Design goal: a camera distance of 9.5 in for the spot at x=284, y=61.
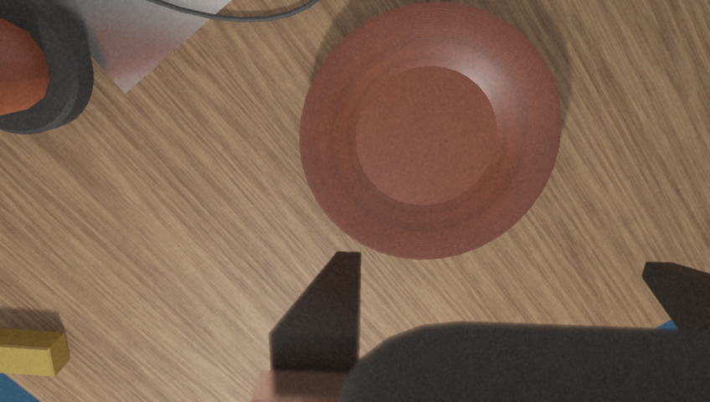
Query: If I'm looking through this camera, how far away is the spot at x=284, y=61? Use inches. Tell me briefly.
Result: The camera is 11.6 in from the spot at x=284, y=61.
